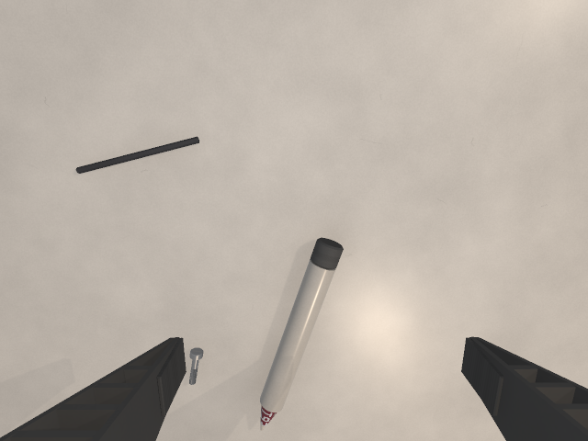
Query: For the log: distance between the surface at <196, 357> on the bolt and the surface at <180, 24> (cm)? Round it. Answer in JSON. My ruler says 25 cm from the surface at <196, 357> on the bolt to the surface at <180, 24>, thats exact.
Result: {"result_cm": 25}
